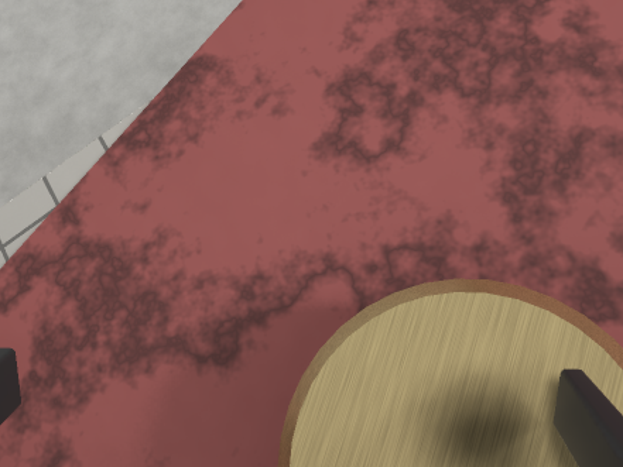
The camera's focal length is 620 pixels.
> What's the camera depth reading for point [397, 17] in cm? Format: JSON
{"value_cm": 20.4}
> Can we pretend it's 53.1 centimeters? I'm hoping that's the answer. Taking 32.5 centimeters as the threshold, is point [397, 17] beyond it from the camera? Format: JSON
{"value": false}
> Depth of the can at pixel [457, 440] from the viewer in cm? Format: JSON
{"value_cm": 12.9}
